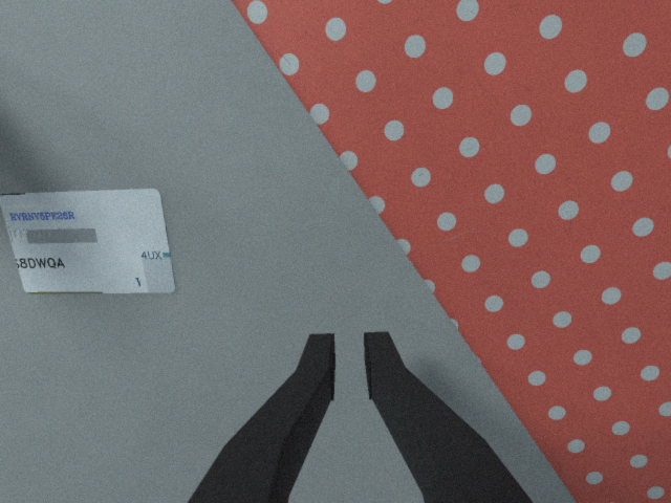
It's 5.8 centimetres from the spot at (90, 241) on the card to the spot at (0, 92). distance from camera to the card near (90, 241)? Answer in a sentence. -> It's 13 centimetres away.
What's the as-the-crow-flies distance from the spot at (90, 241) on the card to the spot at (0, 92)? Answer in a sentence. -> The answer is 5.8 centimetres.
